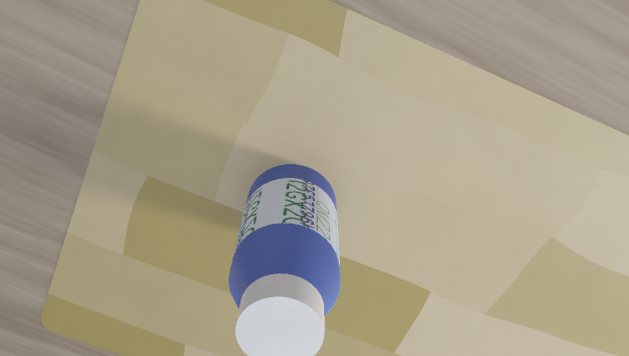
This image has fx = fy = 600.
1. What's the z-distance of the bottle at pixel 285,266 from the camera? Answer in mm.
about 211 mm
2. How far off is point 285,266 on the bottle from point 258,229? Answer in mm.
about 23 mm
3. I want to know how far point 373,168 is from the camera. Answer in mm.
about 276 mm
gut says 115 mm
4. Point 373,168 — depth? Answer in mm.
about 276 mm
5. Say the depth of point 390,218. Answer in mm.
about 288 mm
